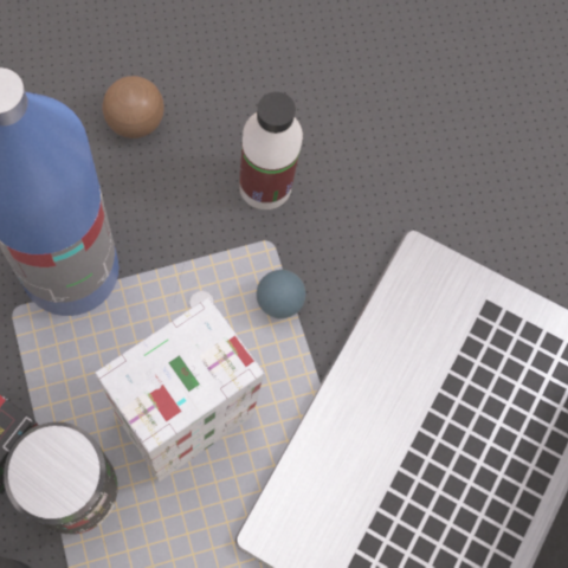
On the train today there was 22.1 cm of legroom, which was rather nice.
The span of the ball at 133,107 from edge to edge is 5.4 cm.
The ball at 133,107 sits 83.5 cm from the camera.
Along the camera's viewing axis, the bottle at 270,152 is 75.8 cm out.
